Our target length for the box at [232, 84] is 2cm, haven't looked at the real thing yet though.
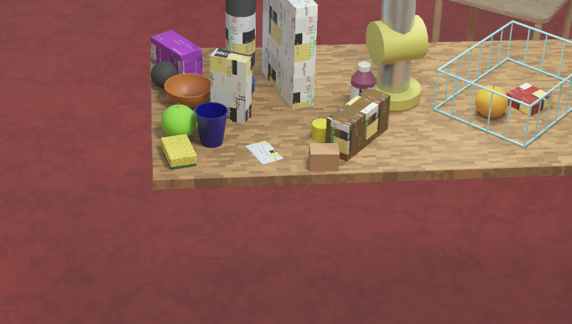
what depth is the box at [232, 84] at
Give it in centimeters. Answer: 295 centimetres.
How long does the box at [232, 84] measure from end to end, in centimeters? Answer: 17 centimetres.
